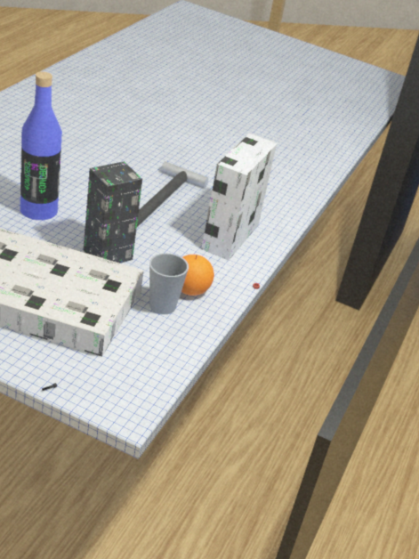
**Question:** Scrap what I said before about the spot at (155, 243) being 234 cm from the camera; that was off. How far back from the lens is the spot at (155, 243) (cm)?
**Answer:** Approximately 170 cm.

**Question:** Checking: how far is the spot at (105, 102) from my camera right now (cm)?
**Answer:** Estimated at 216 cm.

